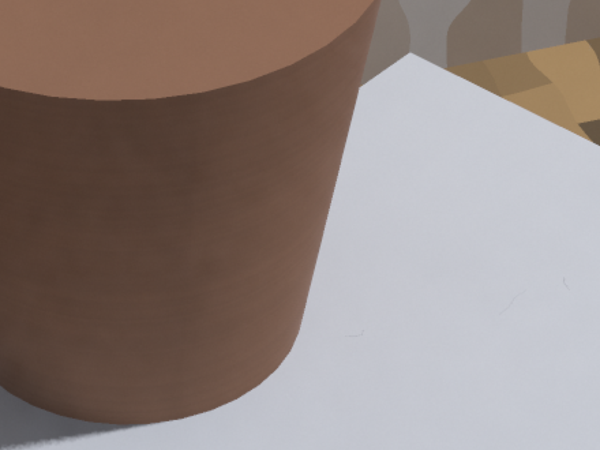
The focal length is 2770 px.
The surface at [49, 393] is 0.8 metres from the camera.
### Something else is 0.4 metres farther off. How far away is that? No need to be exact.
1.2 metres.

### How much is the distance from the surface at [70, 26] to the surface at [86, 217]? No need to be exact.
0.05 metres.

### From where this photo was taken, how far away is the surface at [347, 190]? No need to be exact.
0.89 metres.

